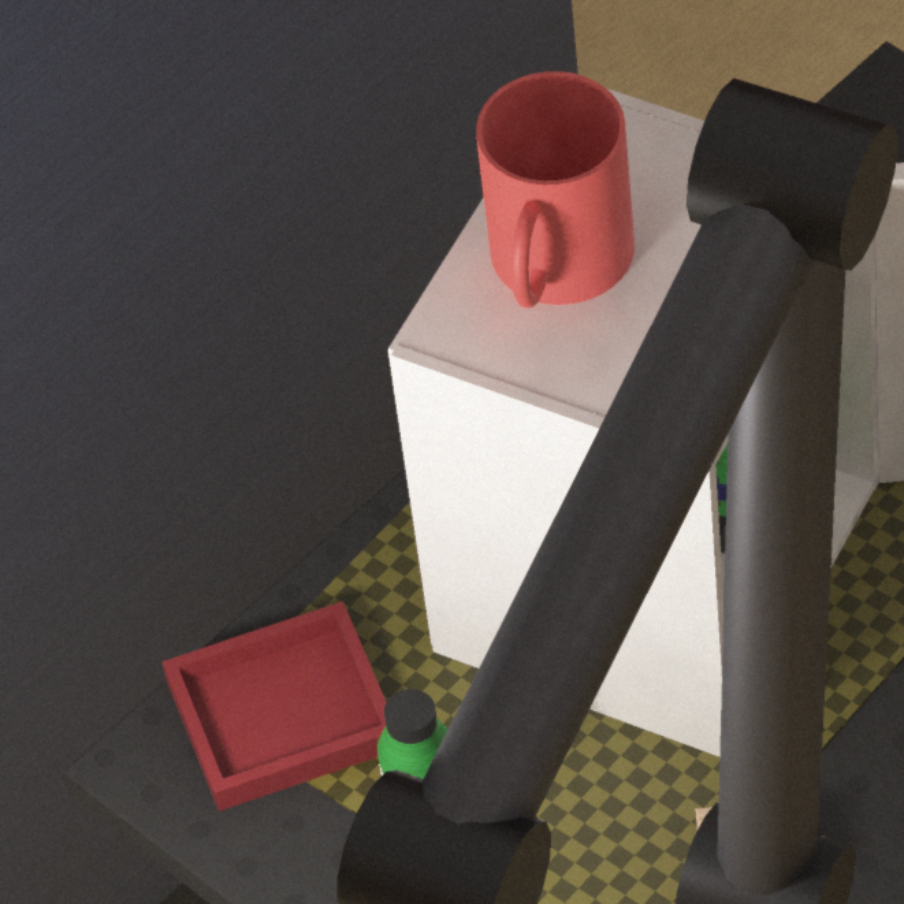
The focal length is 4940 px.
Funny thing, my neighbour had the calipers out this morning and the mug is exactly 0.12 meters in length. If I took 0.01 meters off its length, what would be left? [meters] 0.11 meters
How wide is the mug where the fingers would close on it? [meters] 0.07 meters
